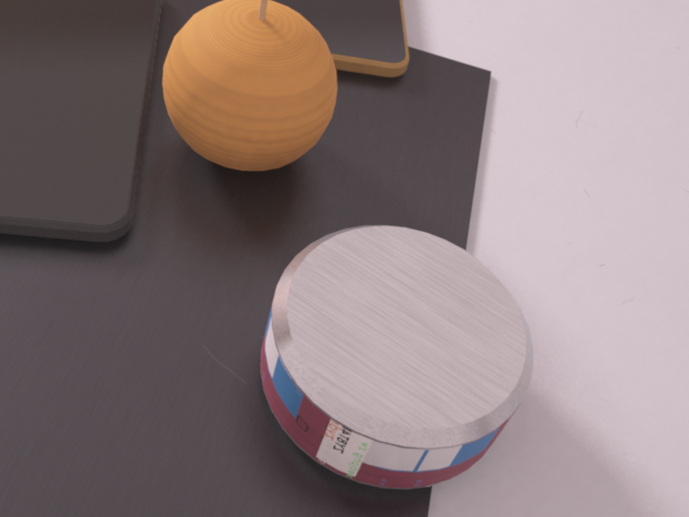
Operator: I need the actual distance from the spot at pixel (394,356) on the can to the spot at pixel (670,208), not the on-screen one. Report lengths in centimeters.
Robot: About 19.3 cm, straight-line.
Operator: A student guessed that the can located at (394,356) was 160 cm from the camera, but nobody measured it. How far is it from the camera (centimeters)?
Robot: The depth is 25.9 cm.
